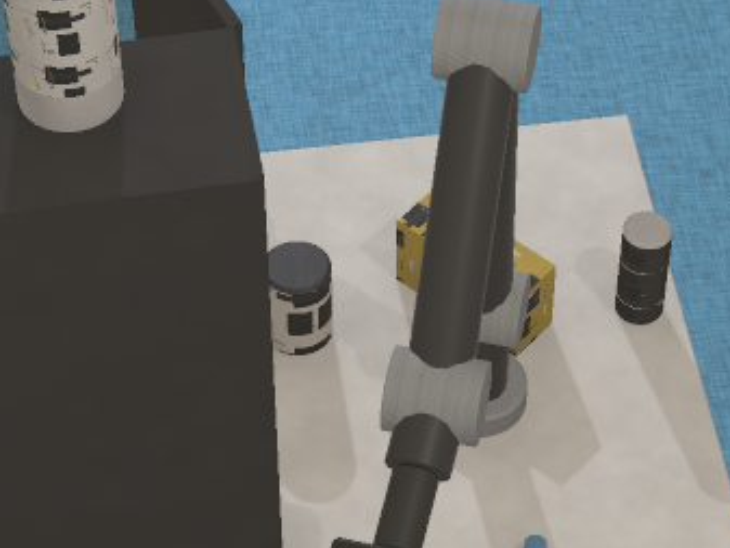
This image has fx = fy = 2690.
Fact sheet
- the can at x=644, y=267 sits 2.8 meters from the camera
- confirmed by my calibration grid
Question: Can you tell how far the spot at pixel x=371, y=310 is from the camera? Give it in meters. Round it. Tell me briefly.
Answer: It's 2.9 meters away.

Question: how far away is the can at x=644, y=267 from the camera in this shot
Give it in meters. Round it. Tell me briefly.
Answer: The camera is 2.8 meters from the can at x=644, y=267.

